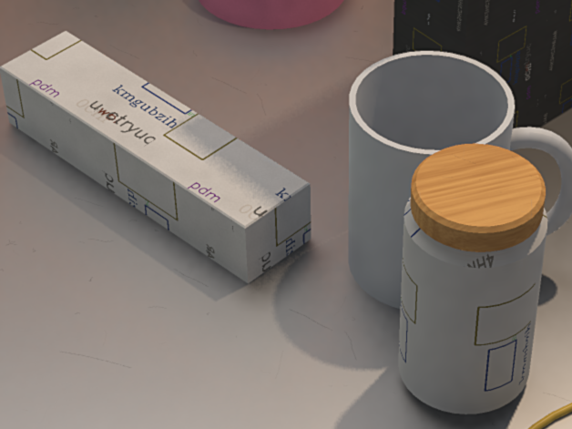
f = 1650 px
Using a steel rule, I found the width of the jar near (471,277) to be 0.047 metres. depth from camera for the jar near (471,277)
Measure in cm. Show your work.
True size: about 4.7 cm (your figure)
Edges: (401, 276), (540, 281)
Apparent size = sqrt((540 - 401)^2 + (281 - 276)^2) = 139 px
Distance = focal length * true size / apparent size = 1650 * 4.7 / 139 = 55.8 cm
